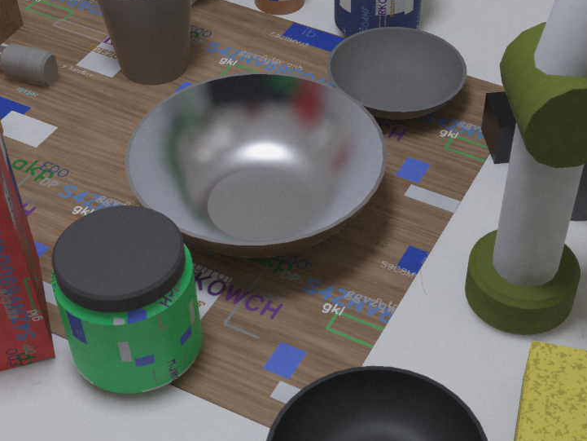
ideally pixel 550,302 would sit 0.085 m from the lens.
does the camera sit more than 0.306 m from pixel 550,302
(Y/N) Y
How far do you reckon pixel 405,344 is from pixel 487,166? 0.193 m
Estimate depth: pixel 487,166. 0.803 m
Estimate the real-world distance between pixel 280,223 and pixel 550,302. 0.209 m
